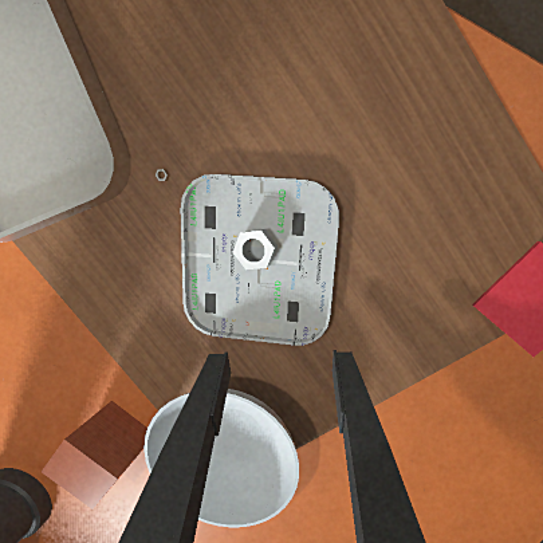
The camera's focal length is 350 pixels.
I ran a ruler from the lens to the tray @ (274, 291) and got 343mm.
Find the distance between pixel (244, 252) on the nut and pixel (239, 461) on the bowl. about 240mm
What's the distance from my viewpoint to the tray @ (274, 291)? 343mm
